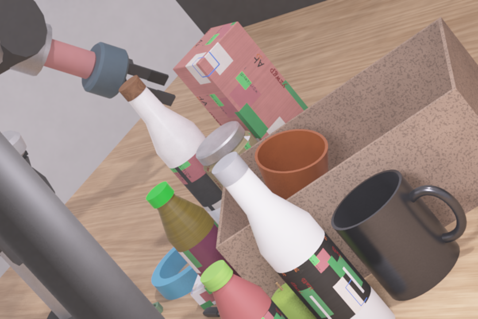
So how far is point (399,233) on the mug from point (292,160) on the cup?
0.24m
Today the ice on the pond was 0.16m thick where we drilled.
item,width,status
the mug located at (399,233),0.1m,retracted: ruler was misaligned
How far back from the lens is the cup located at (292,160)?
1.7m
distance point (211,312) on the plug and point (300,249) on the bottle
0.36m
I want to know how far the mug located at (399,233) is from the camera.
1.49m
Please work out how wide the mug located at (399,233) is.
0.11m
